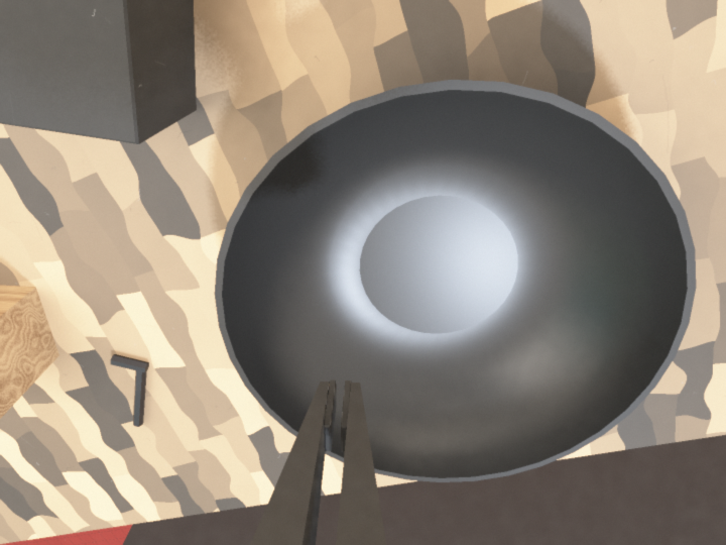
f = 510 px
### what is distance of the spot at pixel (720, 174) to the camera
218 millimeters

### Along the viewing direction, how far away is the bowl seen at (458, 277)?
246 millimeters

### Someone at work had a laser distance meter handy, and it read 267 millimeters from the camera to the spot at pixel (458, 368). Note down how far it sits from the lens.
267 millimeters

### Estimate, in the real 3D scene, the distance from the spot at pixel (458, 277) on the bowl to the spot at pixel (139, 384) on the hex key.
190 millimeters

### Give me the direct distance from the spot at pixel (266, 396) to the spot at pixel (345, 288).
63 millimeters

